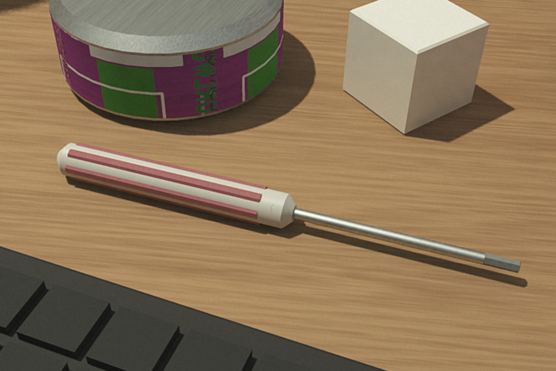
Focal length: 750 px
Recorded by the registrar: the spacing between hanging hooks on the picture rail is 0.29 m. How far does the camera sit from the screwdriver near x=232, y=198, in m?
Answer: Looks like 0.224 m.
